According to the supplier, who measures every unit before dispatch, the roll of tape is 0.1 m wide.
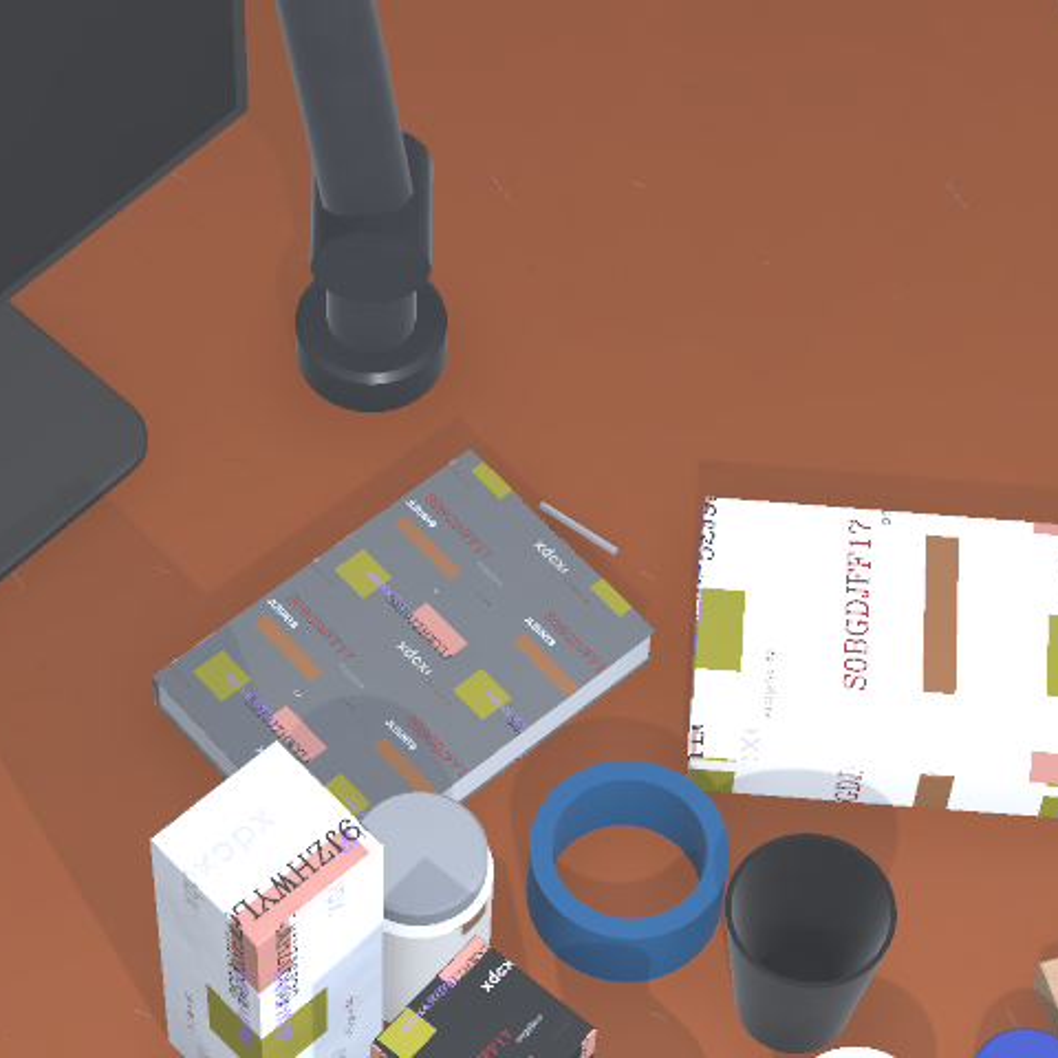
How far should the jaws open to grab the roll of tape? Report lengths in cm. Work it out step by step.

Physical span ~ 10.0 cm (from the question)
No estimate is needed, so the answer is 10.0 cm.
